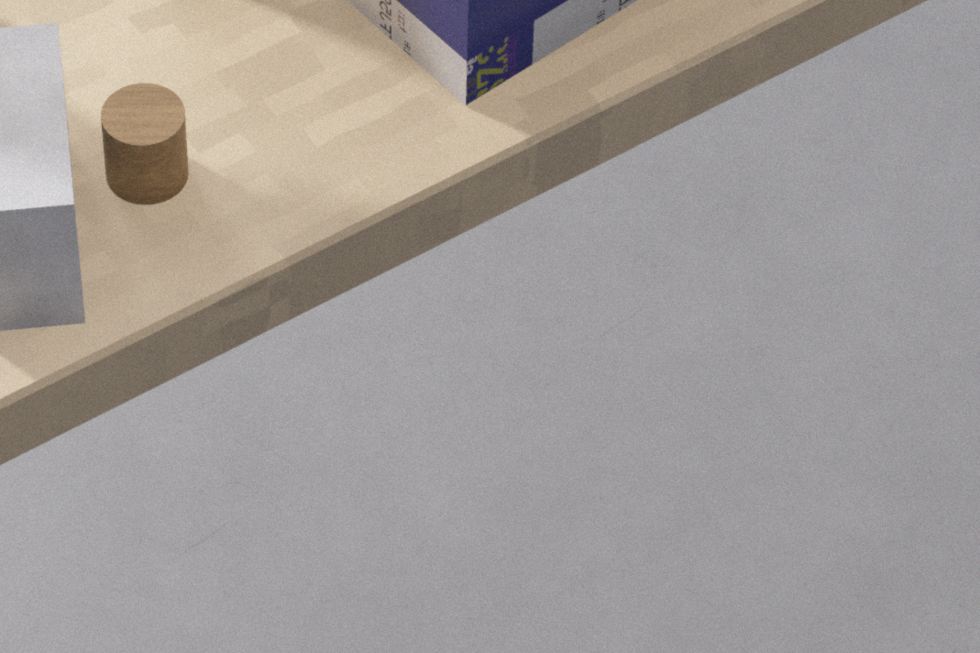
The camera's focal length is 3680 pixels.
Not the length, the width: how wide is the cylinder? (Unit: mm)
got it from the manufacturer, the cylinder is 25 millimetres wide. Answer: 25 millimetres
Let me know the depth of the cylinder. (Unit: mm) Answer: 1111 millimetres
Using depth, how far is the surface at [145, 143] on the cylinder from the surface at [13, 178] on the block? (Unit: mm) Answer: 58 millimetres
